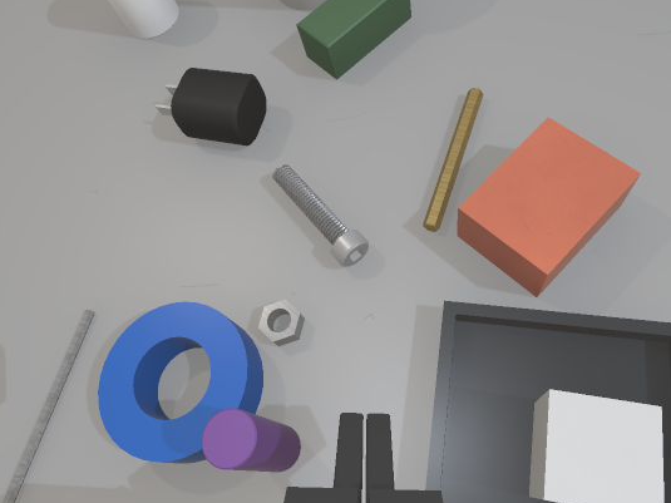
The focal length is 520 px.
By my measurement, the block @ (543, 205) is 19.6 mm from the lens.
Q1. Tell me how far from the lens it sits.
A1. About 19.6 cm, going by the photo. Is 19.6 mm a typo?

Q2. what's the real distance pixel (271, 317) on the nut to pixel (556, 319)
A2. 11.4 cm.

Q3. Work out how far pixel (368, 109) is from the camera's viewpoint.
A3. 26.2 cm.

